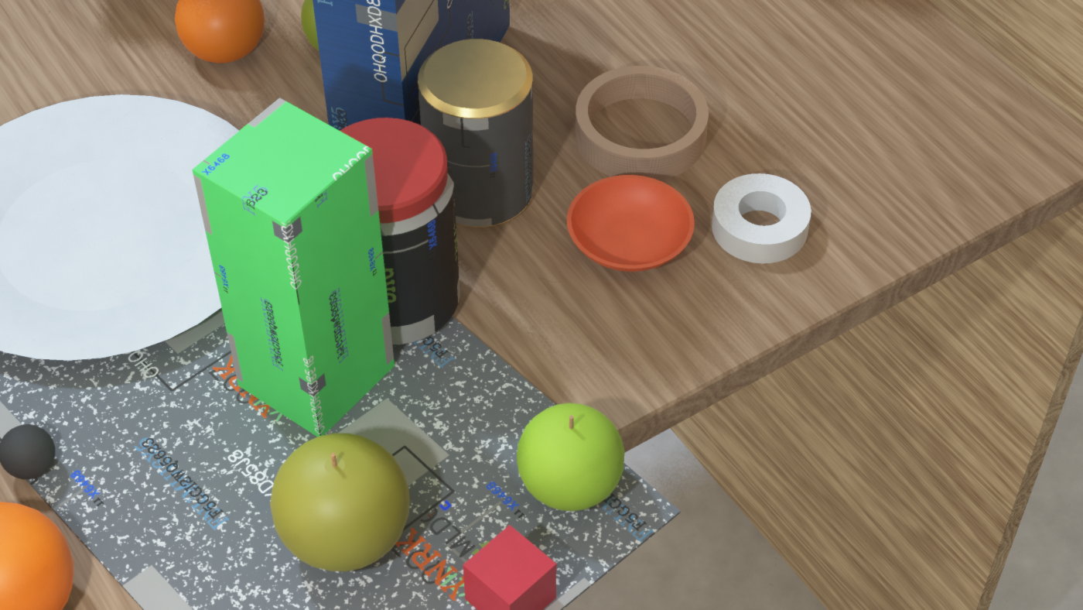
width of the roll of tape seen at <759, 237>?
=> About 6 cm.
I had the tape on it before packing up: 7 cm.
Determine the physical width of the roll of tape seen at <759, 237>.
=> 7 cm.
